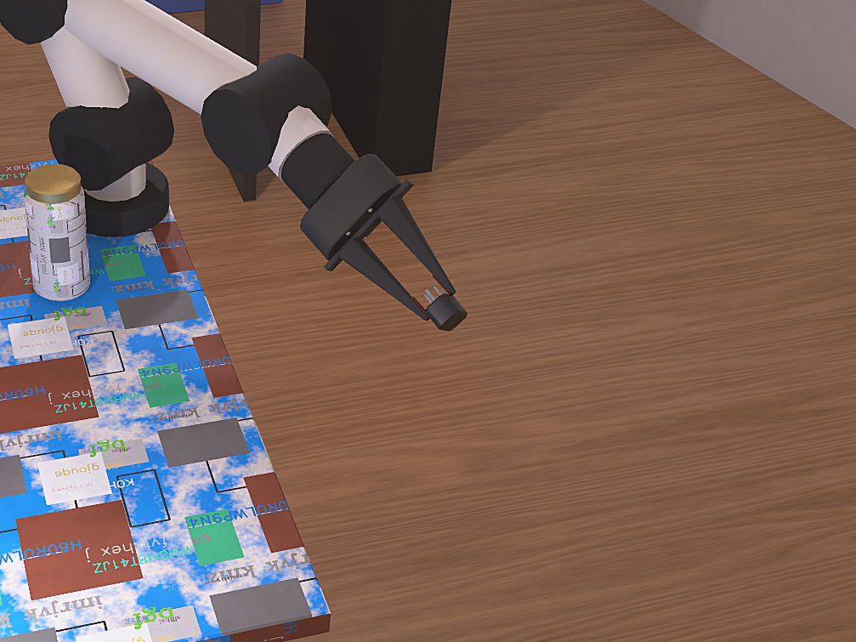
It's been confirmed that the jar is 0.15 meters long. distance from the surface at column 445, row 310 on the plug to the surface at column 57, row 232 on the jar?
0.41 meters

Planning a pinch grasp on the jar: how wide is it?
0.06 meters

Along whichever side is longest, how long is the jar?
0.15 meters

